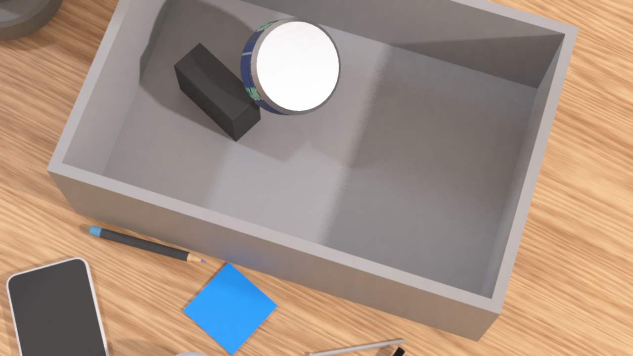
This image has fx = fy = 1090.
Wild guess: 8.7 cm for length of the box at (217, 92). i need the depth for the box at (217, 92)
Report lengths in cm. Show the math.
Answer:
True span ≈ 9.0 cm
Opposite edges: (182, 58), (253, 125)
Apparent span = sqrt((253 - 182)^2 + (125 - 58)^2) = 98 px
Depth = focal length * true span / apparent span = 1090 * 9.0 / 98 = 100.1 cm
